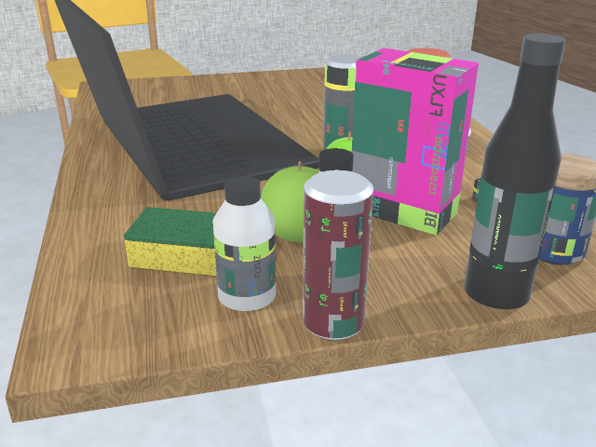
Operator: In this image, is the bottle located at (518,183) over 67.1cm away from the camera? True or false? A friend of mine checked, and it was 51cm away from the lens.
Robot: False.
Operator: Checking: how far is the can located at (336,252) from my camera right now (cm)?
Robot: About 48.5cm.
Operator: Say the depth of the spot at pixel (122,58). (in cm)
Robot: About 237.3cm.
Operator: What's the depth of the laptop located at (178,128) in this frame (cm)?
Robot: About 92cm.
